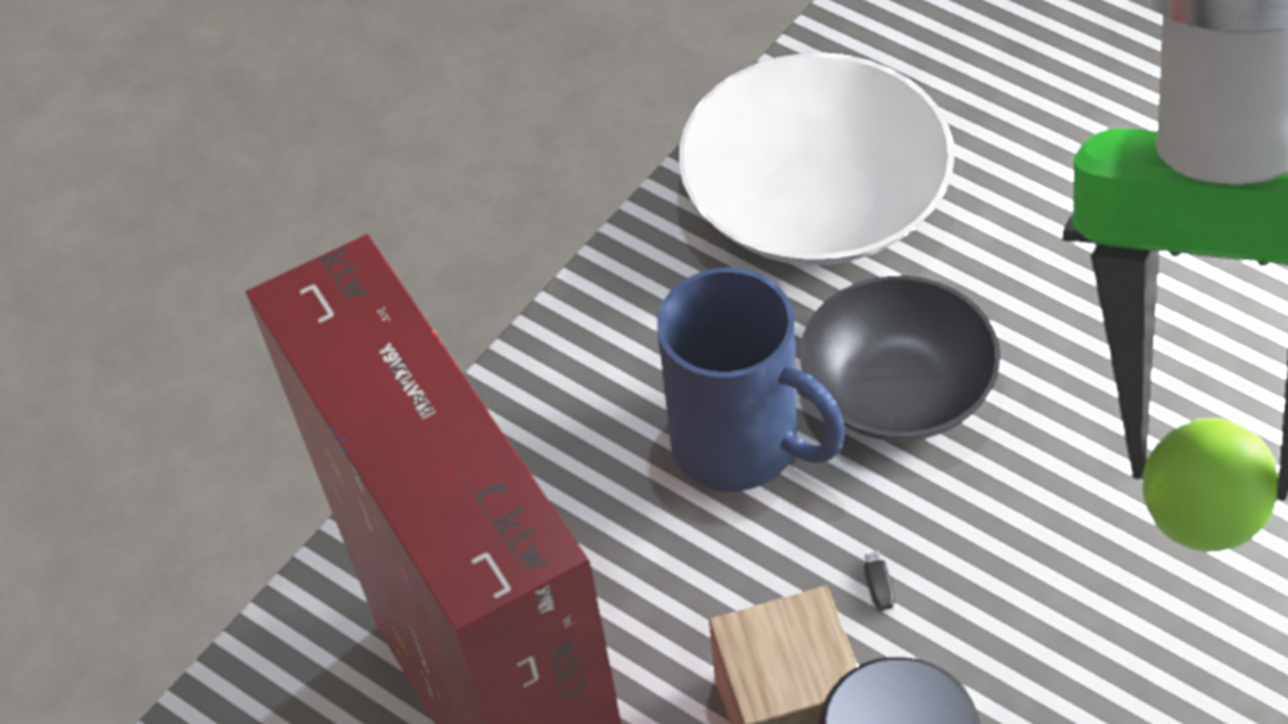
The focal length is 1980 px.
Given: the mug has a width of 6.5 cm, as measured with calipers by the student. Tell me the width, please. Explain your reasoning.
True size = 6.5 cm (given)
There's nothing to calculate: the width is 6.5 cm.
